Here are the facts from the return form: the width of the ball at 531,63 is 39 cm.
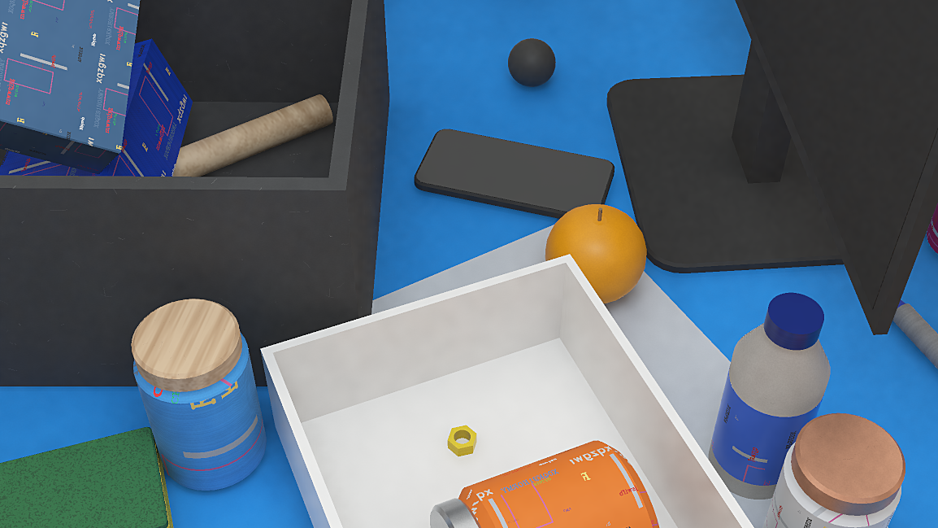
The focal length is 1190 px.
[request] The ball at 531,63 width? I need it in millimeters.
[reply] About 39 millimeters, going by the photo. Is 39 cm a typo?
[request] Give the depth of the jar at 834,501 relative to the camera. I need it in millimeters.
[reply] 600 millimeters.
